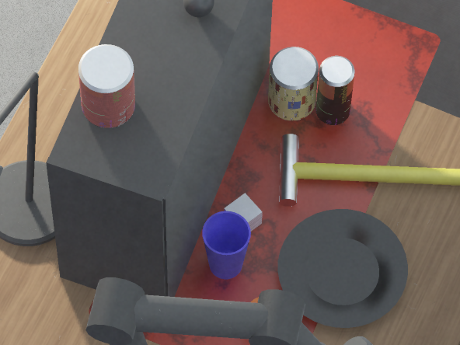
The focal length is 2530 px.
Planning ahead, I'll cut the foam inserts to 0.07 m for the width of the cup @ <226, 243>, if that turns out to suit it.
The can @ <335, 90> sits 3.78 m from the camera.
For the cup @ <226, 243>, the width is 0.06 m.
